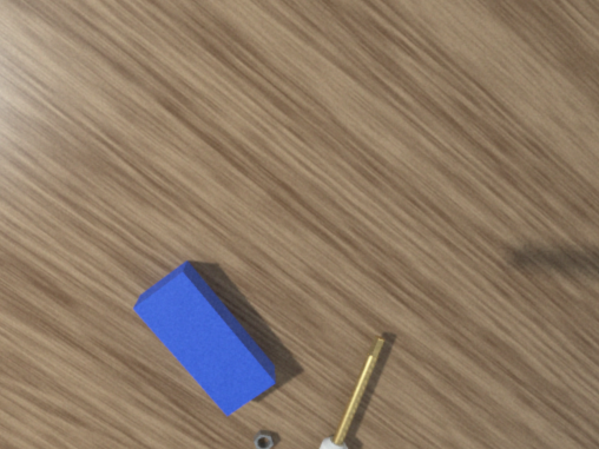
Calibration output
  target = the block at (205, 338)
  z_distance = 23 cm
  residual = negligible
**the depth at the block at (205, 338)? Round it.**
23 cm

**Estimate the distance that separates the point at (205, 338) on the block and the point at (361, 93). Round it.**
11 cm

